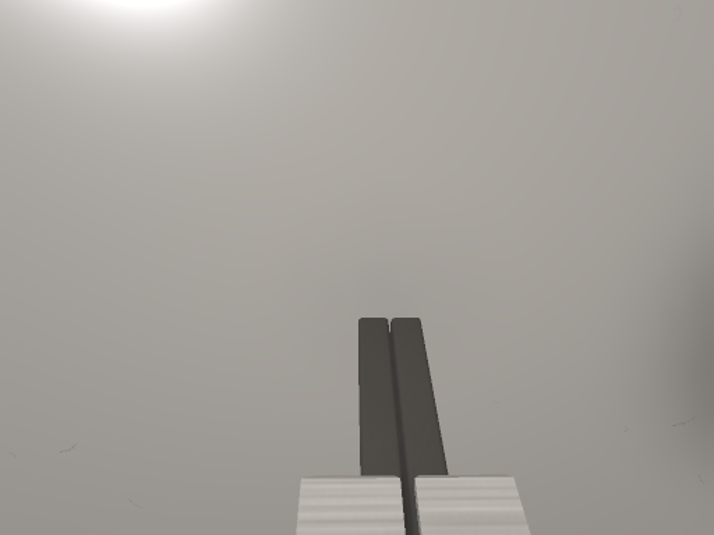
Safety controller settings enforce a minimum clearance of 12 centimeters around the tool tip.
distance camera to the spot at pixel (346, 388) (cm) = 15.5
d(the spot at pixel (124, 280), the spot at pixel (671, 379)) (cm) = 18.7
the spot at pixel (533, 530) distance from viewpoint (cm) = 19.2
